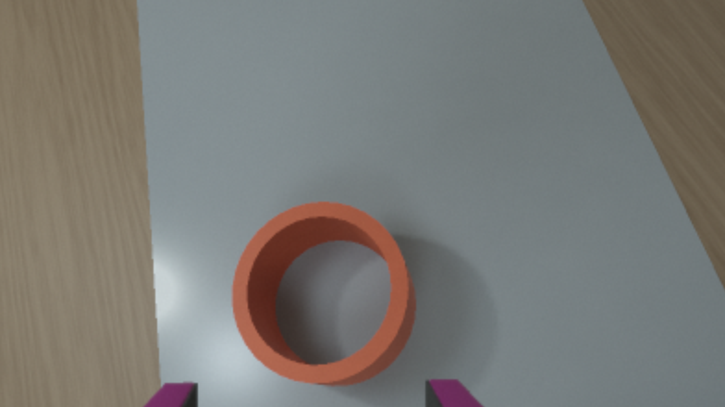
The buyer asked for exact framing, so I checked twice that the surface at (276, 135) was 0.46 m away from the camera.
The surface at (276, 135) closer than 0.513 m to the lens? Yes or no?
yes
